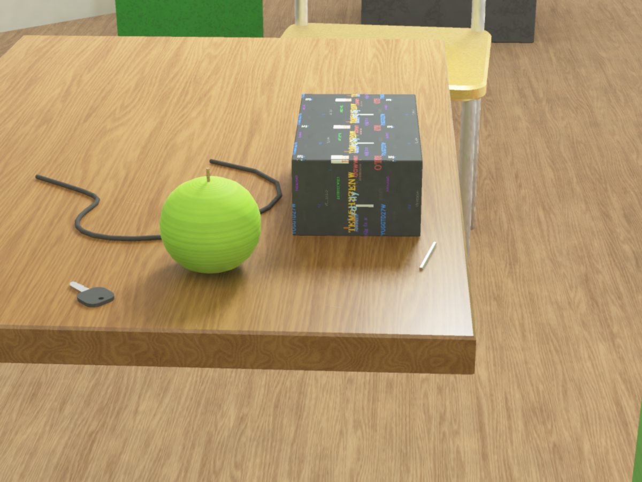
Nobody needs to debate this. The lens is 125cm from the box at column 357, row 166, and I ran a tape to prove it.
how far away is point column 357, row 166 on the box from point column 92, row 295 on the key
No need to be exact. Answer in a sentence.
I get 29cm.
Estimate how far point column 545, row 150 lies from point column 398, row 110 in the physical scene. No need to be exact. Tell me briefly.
Straight line: 301cm.
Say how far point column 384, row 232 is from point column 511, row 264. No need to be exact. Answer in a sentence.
I get 227cm.
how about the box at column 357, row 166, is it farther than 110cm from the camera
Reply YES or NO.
YES
